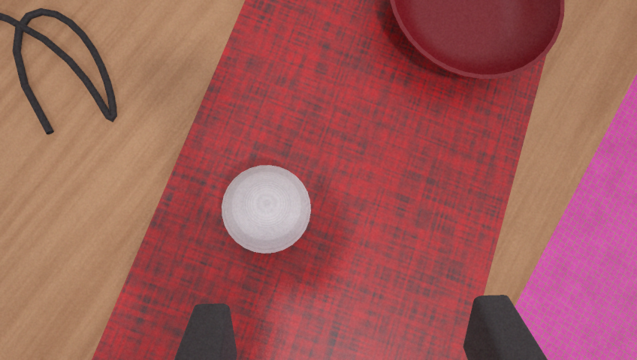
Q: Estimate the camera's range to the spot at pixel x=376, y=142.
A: 322 mm
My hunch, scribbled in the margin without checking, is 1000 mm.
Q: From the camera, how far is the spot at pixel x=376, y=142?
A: 322 mm
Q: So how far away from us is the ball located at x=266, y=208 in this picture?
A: 252 mm
